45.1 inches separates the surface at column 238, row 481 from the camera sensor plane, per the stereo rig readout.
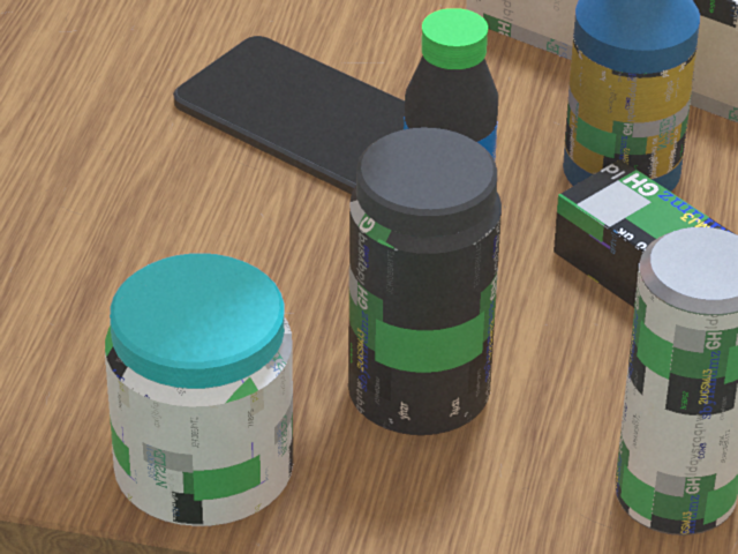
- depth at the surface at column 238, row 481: 45.1 inches
